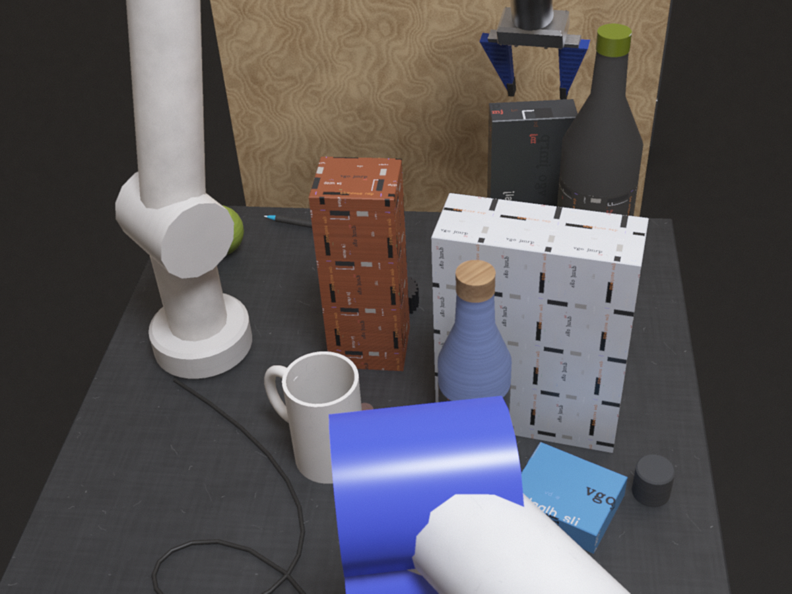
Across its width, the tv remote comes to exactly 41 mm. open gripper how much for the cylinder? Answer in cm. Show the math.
Distance ≈ 85.3 cm
Endpoints: (633, 477), (672, 484)
Size in the image = √((672 - 633)² + (484 - 477)²) = 40 px
Focal length ≈ 1010 px
Actual size = distance · size in the image / focal length = 85.3 · 40 / 1010 = 3.4 cm
